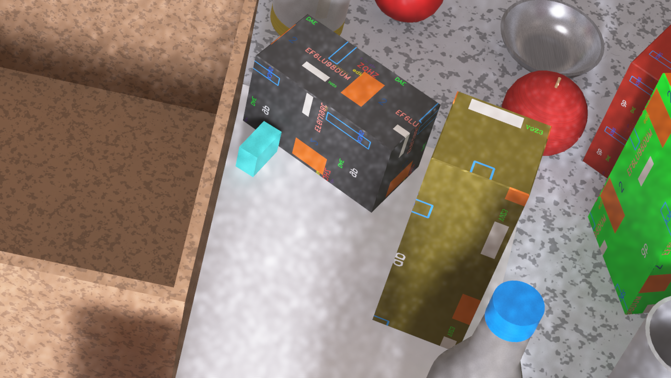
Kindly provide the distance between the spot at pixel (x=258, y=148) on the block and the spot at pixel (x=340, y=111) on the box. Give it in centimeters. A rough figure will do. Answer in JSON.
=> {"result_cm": 8}
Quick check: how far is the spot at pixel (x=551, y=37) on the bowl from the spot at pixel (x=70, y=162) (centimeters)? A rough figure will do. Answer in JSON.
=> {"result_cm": 45}
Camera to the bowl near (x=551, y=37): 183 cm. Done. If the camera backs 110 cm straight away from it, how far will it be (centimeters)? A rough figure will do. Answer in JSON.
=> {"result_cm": 293}
